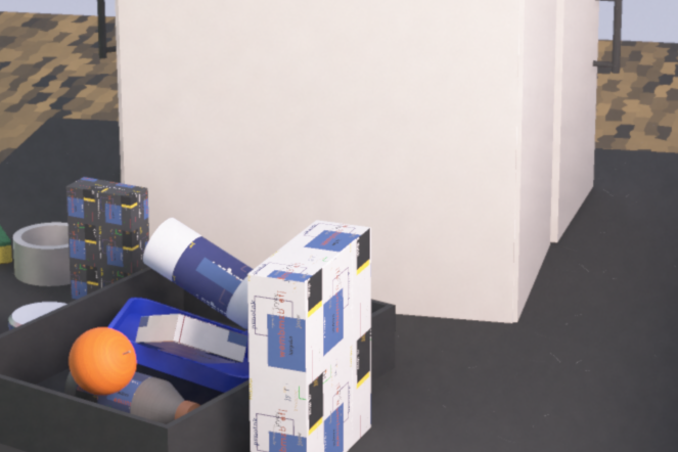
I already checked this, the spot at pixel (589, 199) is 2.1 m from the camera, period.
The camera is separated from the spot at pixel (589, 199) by 2.1 m.
